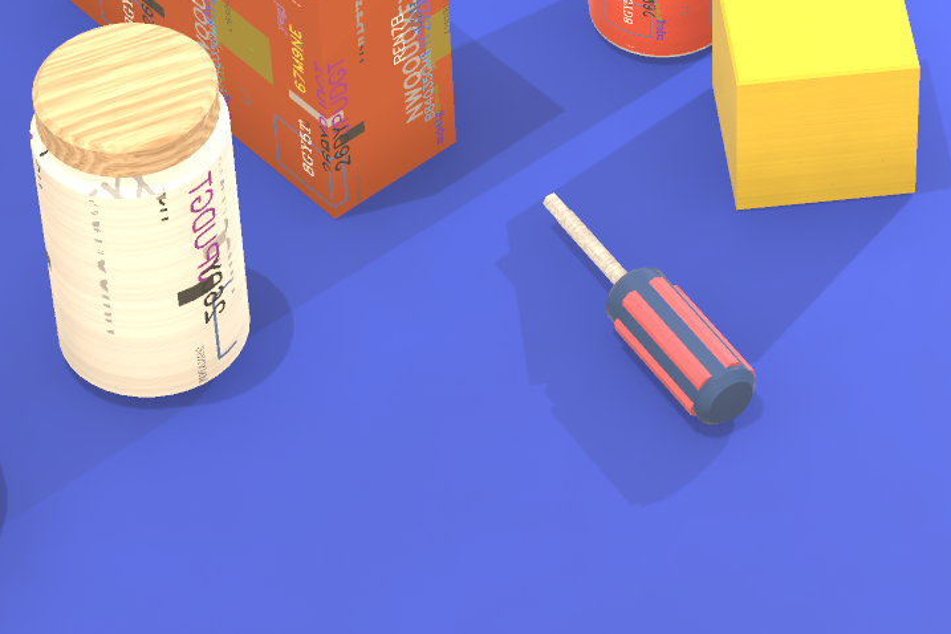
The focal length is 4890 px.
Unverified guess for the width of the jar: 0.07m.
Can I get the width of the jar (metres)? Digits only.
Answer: 0.06
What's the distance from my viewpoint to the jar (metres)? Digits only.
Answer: 1.55
